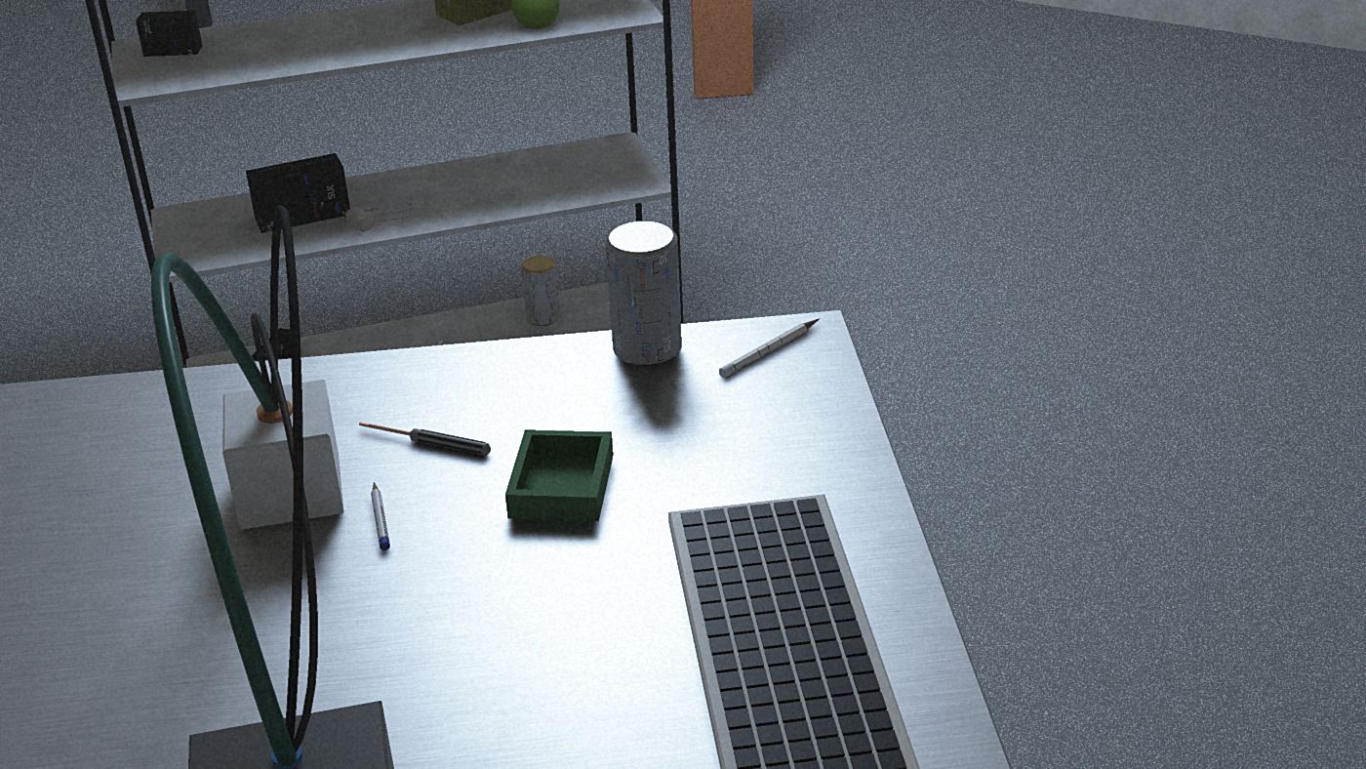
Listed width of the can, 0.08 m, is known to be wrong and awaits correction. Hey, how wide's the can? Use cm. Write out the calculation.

Depth ~ 154.3 cm
Endpoints: (609, 295), (679, 292)
Apparent size = sqrt((679 - 609)**2 + (295 - 292)**2) = 70 px
Focal length ~ 1690 px
Actual size = depth * apparent size / focal length = 154.3 * 70 / 1690 = 6.4 cm
